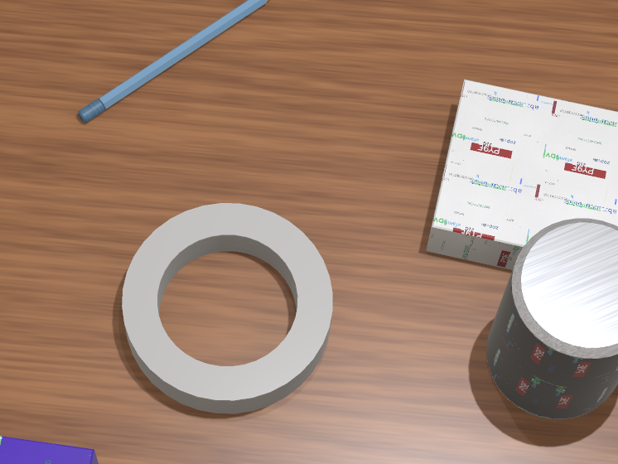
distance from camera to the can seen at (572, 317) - 0.89m
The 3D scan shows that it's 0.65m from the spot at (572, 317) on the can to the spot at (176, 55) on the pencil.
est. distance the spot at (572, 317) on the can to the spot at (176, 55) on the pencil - 0.65m
